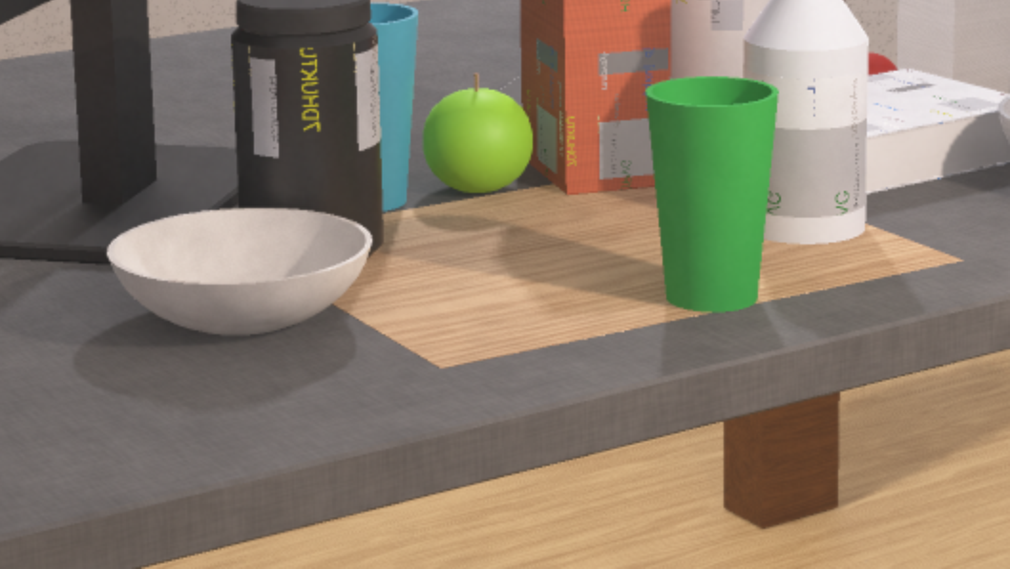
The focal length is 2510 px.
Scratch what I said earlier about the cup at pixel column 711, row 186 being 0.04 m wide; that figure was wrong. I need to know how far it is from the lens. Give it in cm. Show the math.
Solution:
Real span: about 5.4 cm
Opposite edges: (657, 194), (766, 194)
Span in pixels = 766 - 657 = 109 px
Distance from the camera = focal length * real span / span in pixels = 2510 * 5.4 / 109 = 124.3 cm
